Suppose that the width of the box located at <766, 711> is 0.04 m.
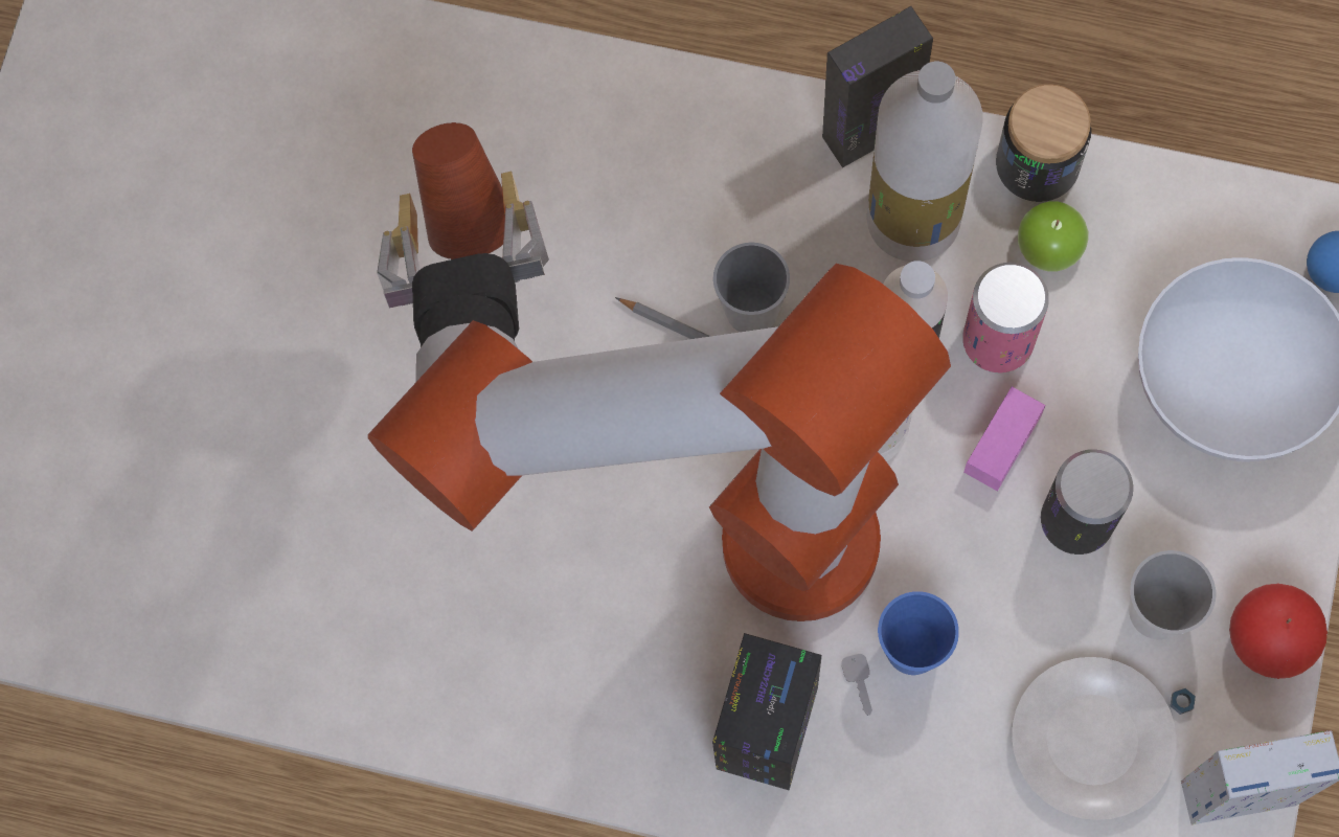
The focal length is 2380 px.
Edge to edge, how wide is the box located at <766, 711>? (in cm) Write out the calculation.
True size = 4.0 cm (as stated)
Answer: 4.0 cm
